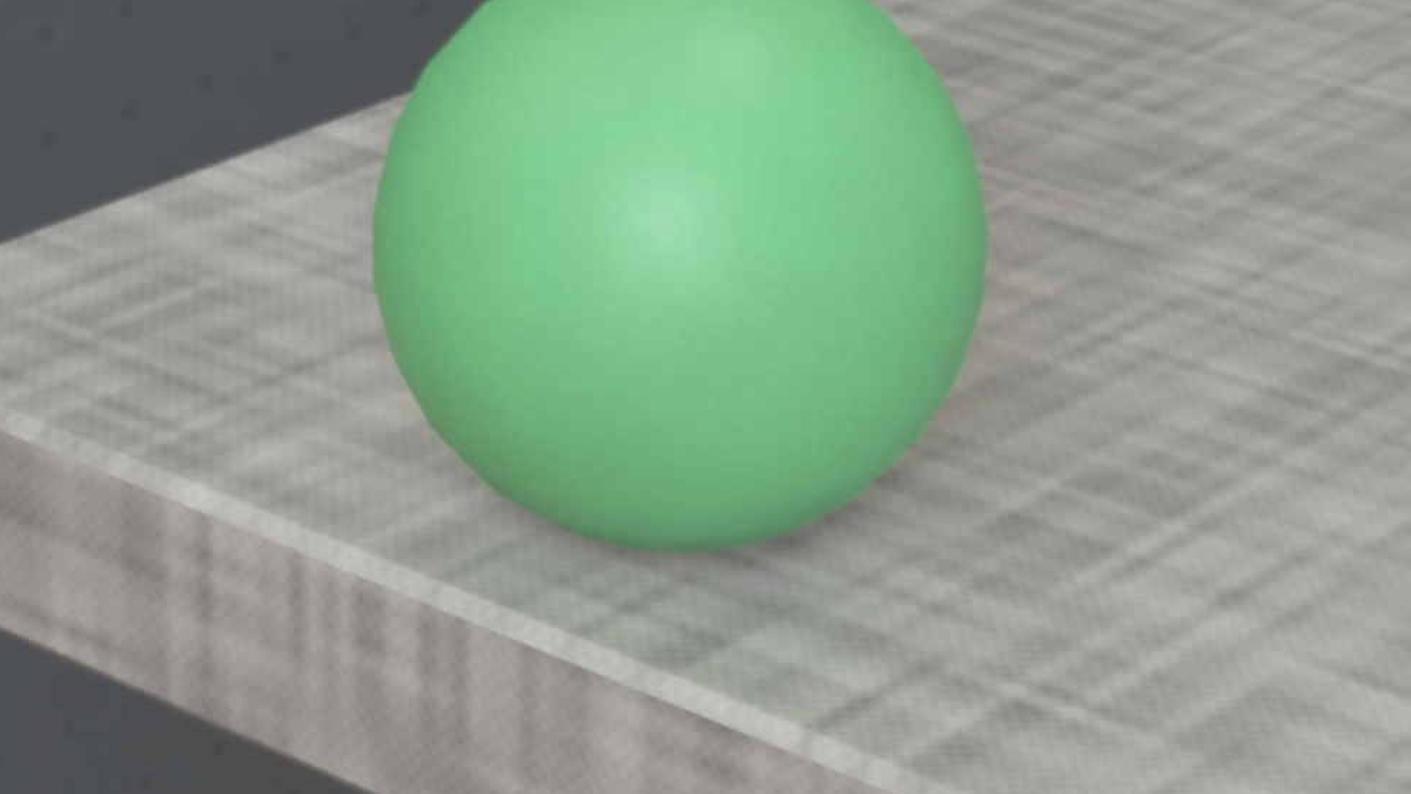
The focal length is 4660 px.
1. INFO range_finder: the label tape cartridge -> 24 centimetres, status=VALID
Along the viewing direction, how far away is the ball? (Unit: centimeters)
47.2 centimetres
